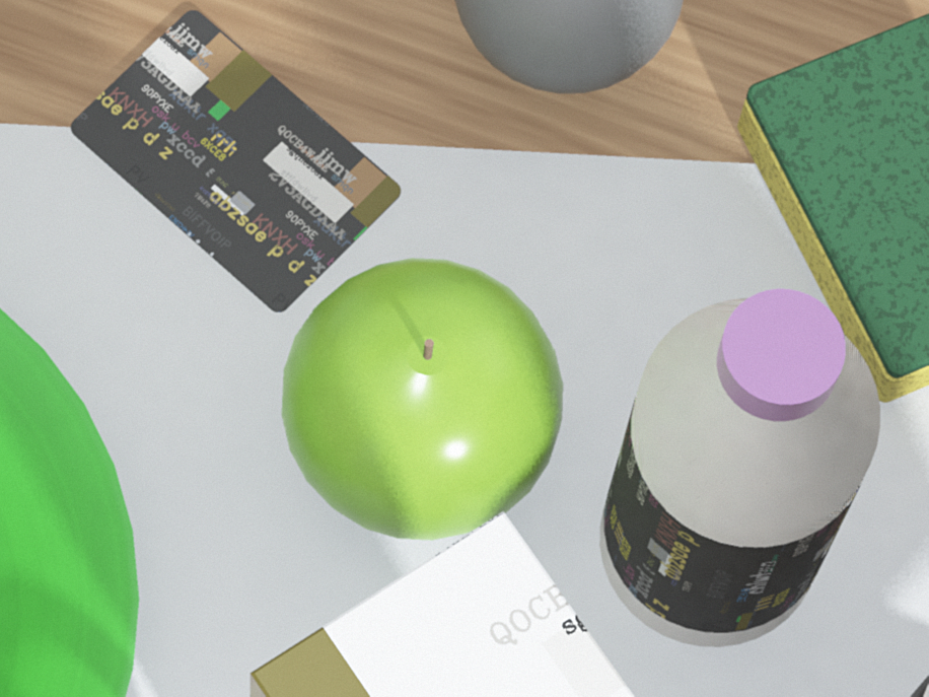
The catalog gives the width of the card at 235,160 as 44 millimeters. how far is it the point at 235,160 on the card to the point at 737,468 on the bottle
186 millimeters
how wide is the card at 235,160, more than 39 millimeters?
yes
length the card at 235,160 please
71 millimeters
